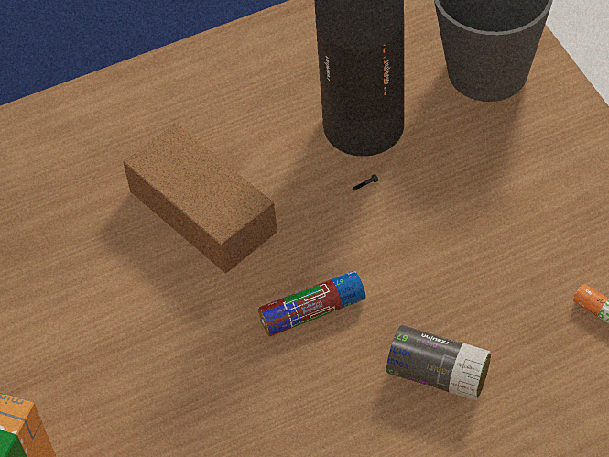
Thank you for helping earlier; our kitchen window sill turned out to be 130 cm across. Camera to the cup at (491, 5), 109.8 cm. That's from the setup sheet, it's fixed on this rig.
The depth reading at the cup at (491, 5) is 109.8 cm.
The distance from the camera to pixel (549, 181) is 104.8 cm.
